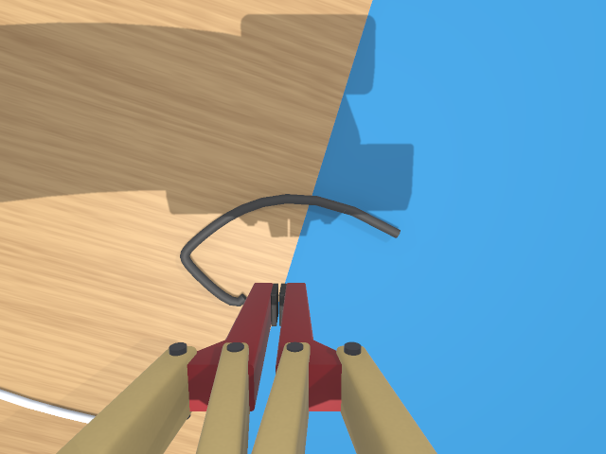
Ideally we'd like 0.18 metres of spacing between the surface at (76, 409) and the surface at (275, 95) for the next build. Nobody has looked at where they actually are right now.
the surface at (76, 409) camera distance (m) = 0.264
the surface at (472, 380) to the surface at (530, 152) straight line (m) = 0.161
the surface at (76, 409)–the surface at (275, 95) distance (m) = 0.249
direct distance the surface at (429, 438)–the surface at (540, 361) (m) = 0.096
